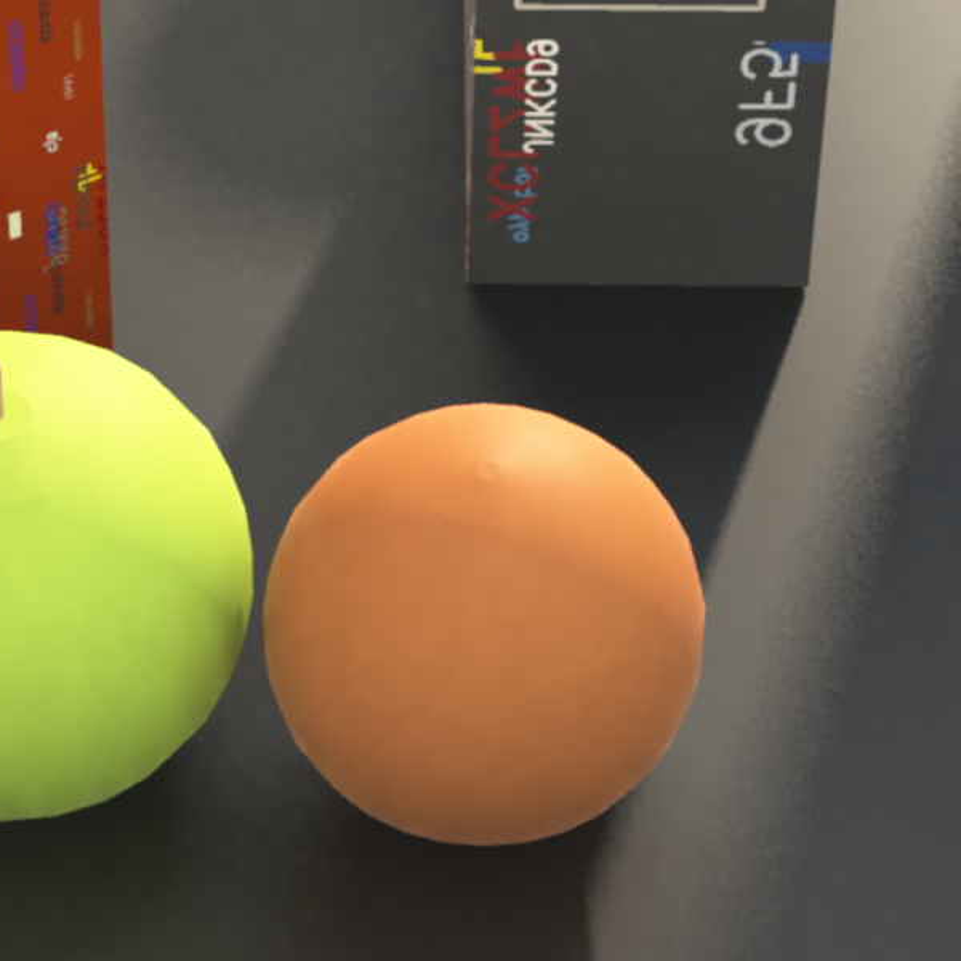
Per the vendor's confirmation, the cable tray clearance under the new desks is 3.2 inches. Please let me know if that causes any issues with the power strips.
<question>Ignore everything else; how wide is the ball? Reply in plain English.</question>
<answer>Around 2.6 inches, I'd say.</answer>
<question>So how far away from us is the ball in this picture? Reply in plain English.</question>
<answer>It's roughly 29.3 inches from the lens.</answer>
